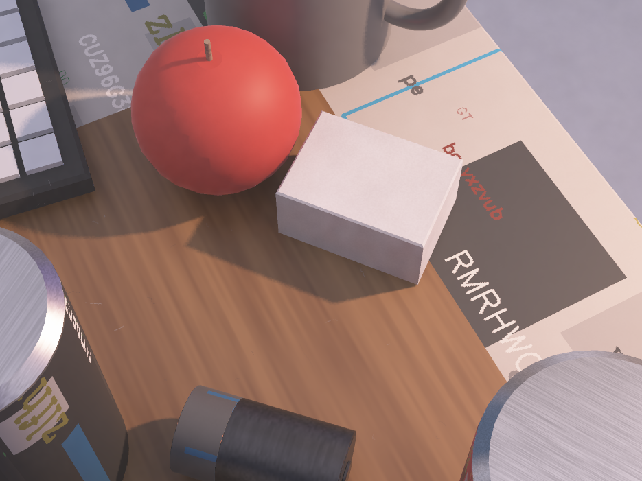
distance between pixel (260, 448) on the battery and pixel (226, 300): 8.4 centimeters
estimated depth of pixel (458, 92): 49.1 centimeters
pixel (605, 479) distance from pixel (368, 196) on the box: 17.3 centimeters
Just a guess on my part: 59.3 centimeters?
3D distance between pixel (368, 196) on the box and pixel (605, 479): 17.3 centimeters
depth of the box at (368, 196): 42.3 centimeters
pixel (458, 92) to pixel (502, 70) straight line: 2.5 centimeters
